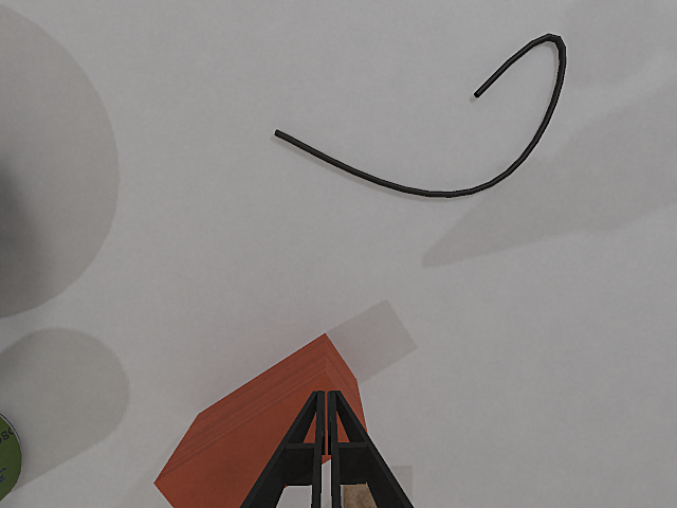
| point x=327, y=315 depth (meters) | 0.202 |
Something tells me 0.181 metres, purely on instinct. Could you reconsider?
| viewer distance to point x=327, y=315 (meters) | 0.202 |
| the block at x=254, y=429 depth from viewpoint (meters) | 0.15 |
